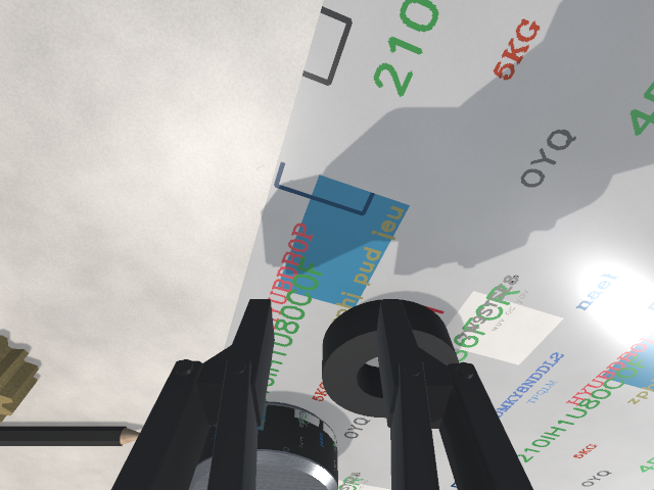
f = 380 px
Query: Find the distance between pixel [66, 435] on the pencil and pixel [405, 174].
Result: 24.5 cm
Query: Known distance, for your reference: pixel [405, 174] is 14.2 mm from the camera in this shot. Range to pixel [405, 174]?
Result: That 14.2 mm doesn't fit this picture. I'd estimate 14.2 cm.
